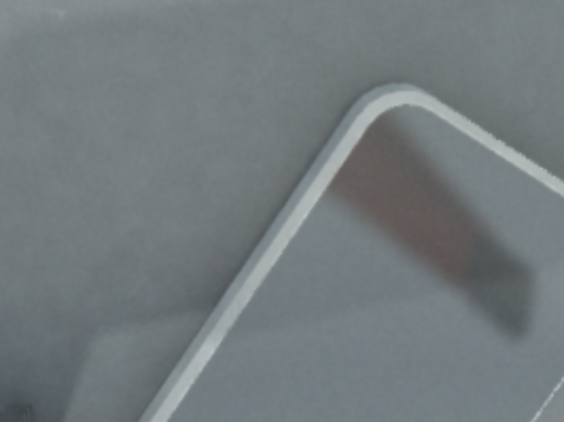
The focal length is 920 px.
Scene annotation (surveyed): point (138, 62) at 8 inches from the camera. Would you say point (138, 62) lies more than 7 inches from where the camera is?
Yes.

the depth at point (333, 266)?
9 inches.

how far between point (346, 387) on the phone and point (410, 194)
2 inches.

